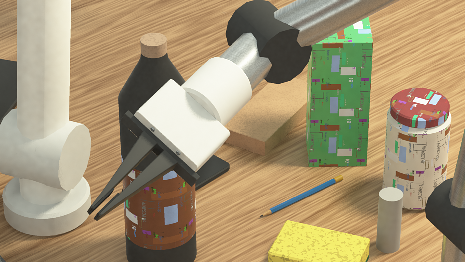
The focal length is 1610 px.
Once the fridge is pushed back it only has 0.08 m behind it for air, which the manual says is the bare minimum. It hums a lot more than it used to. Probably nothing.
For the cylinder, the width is 0.03 m.
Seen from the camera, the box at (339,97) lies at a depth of 2.1 m.
